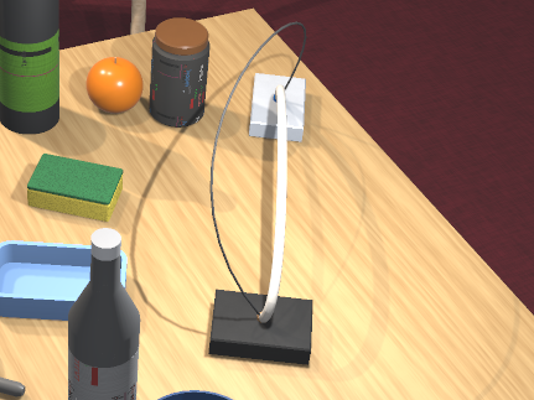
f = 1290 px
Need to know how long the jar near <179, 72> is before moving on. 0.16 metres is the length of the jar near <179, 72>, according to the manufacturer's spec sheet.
0.16 metres

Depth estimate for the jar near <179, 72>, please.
about 1.88 metres

